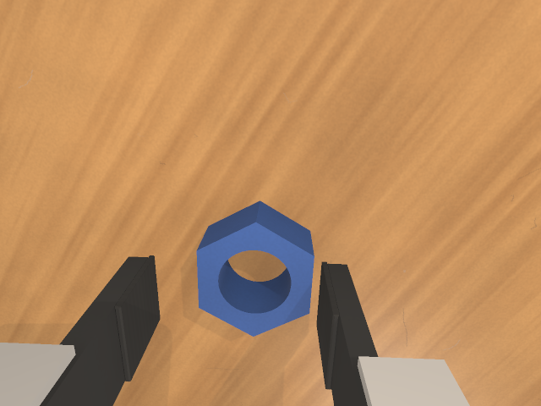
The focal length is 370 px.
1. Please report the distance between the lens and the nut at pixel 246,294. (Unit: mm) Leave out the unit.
115
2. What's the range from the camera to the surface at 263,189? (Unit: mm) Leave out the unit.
112
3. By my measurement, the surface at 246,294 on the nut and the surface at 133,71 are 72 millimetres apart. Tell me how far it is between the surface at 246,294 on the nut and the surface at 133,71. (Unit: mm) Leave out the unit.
72
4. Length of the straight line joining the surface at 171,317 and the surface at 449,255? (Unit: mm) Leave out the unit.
95
